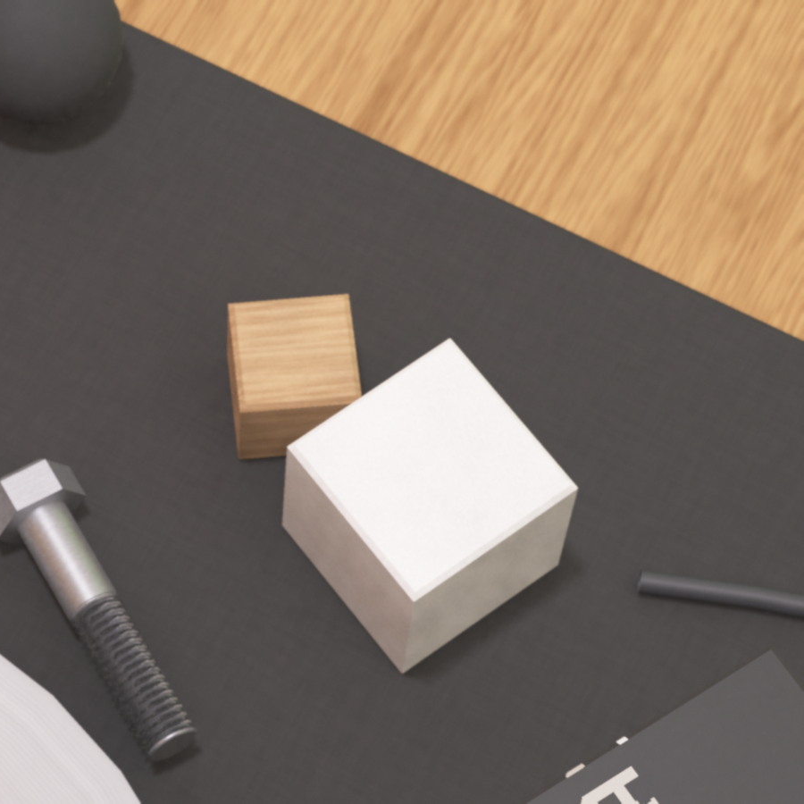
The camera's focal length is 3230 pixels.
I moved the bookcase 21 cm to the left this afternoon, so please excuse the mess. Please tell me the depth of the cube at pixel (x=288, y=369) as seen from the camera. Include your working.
Actual span ≈ 2.7 cm
Endpoints: (231, 382), (357, 368)
Apparent span = √((357 − 231)² + (382 − 368)²) = 127 px
Distance from the camera = focal length × actual span ÷ apparent span = 3230 × 2.7 ÷ 127 = 68.7 cm
